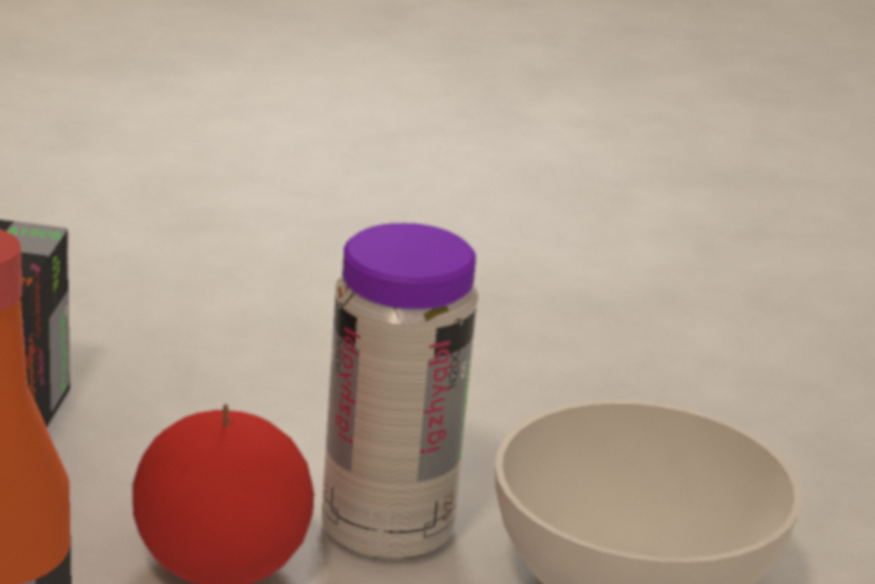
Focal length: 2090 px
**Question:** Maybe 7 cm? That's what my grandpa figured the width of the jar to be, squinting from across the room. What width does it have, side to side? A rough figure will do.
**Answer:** roughly 6 cm

